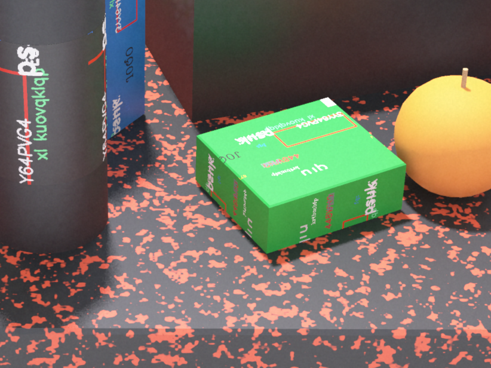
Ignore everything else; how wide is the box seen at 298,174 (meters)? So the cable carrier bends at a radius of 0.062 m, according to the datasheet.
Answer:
About 0.088 m across.
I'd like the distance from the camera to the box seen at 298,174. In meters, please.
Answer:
I'd say 0.787 m.
